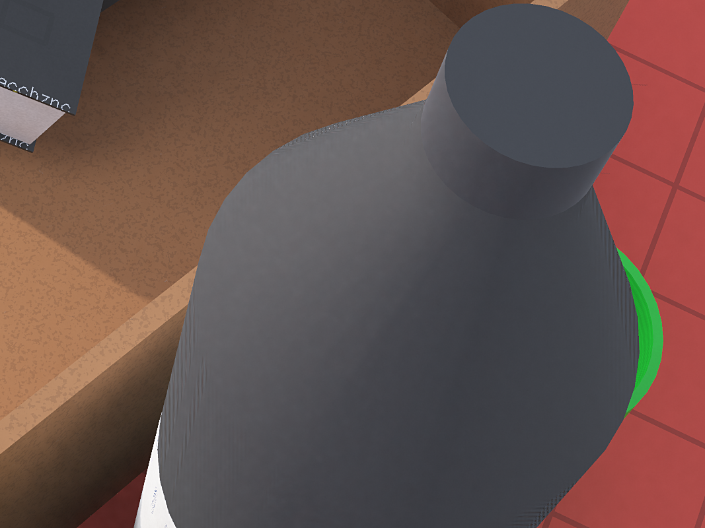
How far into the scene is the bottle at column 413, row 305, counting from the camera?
277 millimetres

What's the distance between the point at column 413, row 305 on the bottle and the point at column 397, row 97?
356 millimetres

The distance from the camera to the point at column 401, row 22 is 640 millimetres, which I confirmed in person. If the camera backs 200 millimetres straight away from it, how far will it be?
840 millimetres

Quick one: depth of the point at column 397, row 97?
623 millimetres

